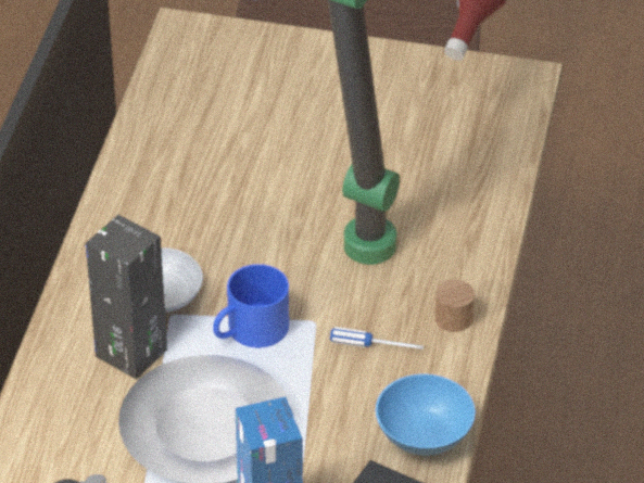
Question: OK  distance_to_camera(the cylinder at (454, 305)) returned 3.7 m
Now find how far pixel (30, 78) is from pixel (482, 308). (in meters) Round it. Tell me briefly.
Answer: I get 0.8 m.

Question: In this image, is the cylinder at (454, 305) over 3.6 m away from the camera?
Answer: yes

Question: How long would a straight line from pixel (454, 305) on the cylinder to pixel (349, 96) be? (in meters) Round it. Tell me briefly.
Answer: Straight line: 0.4 m.

